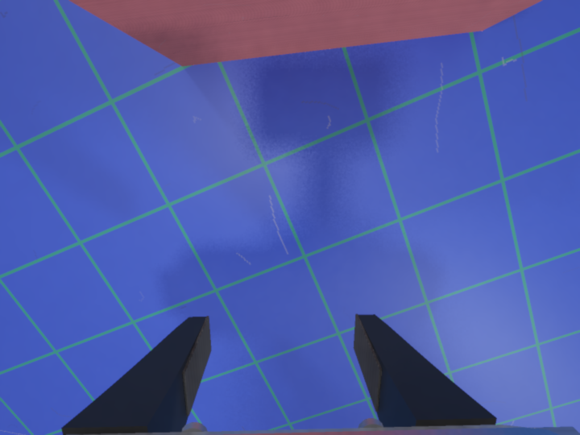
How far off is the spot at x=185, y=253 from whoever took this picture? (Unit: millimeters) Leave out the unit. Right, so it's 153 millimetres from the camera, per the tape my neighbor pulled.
153
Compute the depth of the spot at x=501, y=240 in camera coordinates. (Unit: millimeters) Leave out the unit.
151
